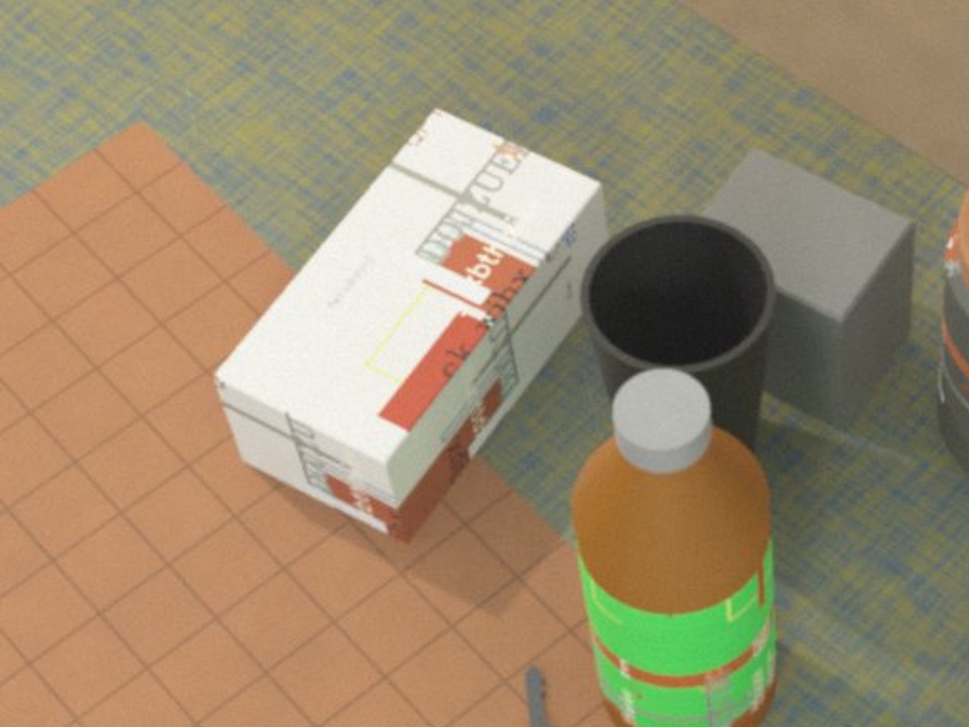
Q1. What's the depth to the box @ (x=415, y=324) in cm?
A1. 96.5 cm

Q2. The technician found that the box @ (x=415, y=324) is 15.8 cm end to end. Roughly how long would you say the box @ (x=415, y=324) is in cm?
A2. 15.8 cm

